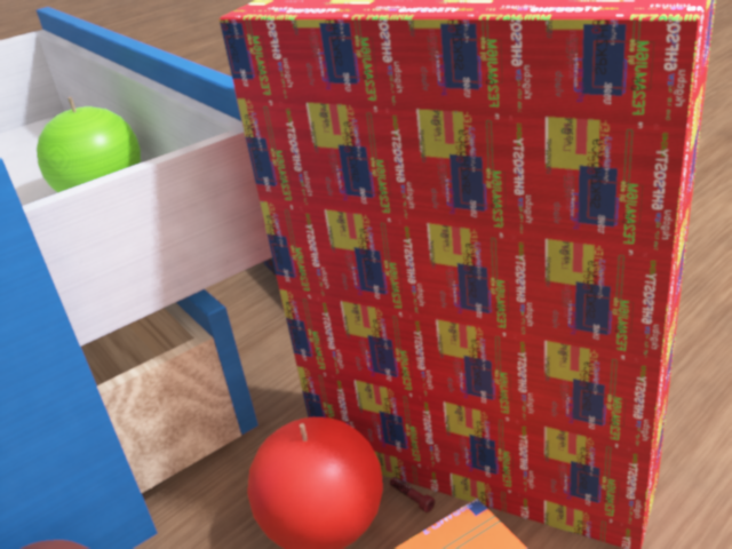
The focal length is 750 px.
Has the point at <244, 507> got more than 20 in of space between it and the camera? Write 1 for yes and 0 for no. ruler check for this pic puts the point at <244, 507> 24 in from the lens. 1
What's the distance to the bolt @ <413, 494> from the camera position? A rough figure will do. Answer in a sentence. The bolt @ <413, 494> sits 23 in from the camera.
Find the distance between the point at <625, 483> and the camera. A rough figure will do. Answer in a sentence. In camera coordinates, the point at <625, 483> has a depth of 20 in.
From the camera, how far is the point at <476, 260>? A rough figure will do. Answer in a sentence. The distance between the lens and the point at <476, 260> is 18 in.
